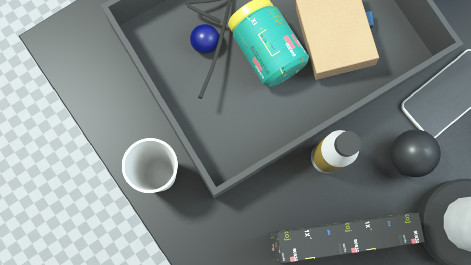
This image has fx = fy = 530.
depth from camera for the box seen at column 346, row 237 659 millimetres
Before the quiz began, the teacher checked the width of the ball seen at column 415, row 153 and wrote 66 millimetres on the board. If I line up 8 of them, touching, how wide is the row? 528 millimetres
